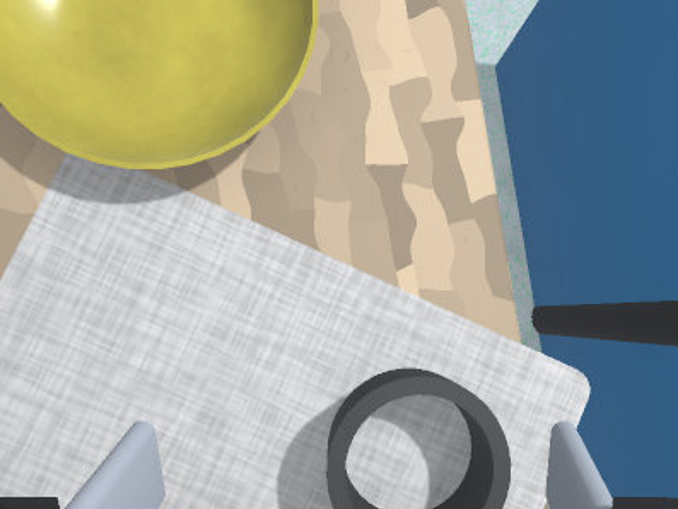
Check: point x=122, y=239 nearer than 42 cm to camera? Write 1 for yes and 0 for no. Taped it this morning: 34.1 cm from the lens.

1

